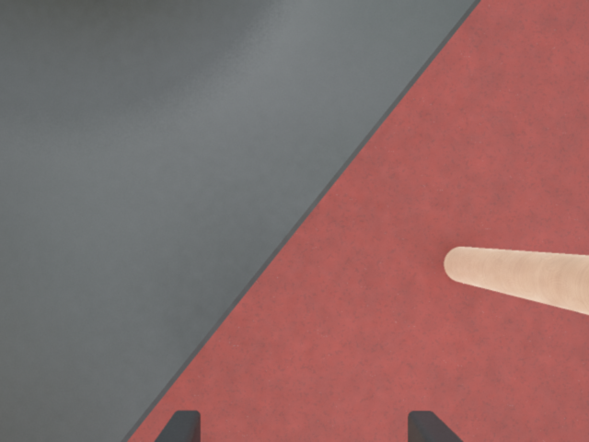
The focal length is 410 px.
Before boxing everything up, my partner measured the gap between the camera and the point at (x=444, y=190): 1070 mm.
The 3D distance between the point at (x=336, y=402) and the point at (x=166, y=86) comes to 1032 mm.
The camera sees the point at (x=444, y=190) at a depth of 1070 mm.
